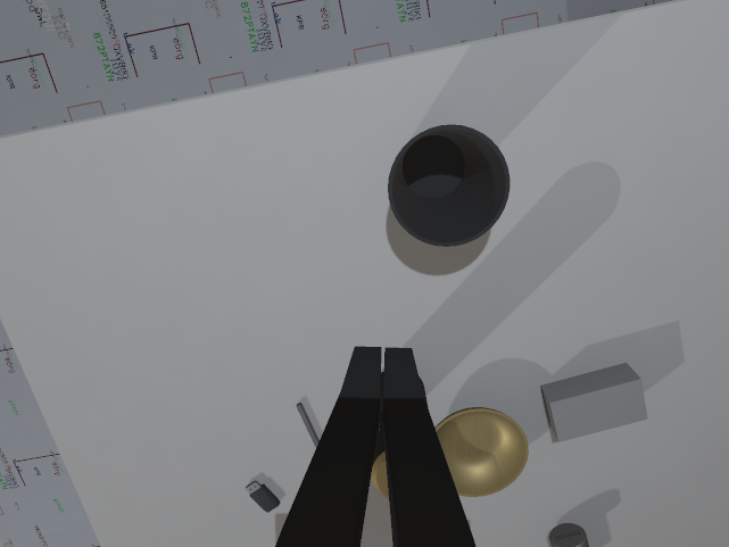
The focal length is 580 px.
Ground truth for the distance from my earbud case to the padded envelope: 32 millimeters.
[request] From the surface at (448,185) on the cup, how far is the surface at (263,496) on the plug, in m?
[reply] 0.369
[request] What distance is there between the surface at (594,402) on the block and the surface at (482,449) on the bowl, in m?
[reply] 0.123
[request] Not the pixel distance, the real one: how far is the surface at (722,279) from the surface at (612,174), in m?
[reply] 0.152
